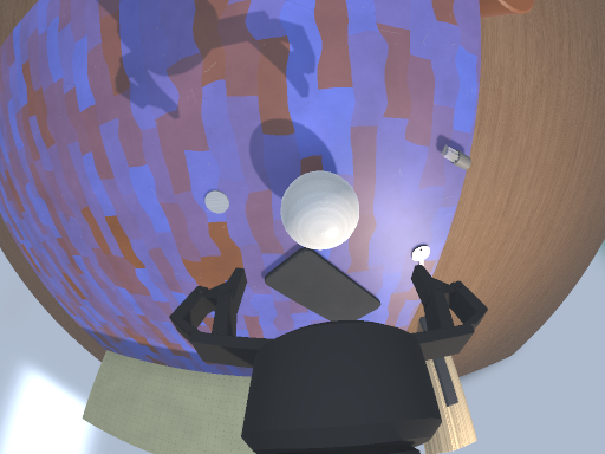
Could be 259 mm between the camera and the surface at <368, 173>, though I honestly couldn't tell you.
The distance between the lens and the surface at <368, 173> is 212 mm.
